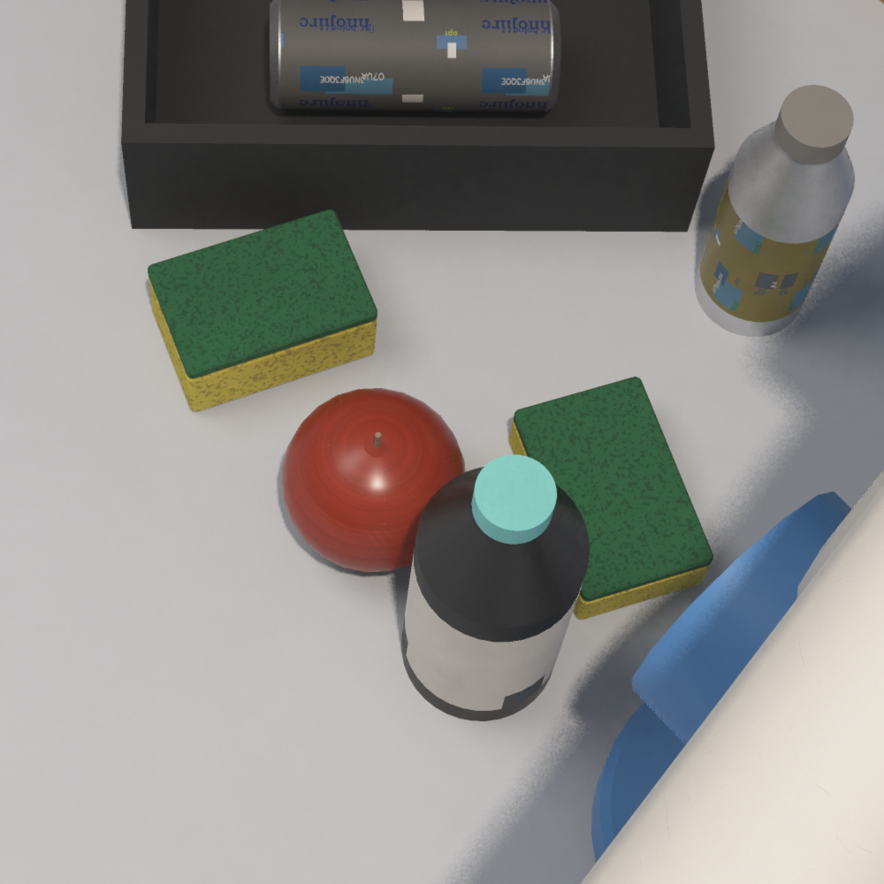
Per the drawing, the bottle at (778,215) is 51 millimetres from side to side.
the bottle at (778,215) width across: 51 millimetres
